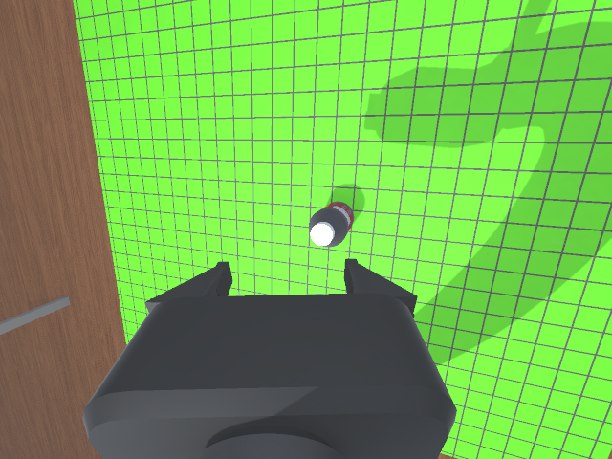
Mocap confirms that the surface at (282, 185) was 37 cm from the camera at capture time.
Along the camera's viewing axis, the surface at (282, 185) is 37 cm out.
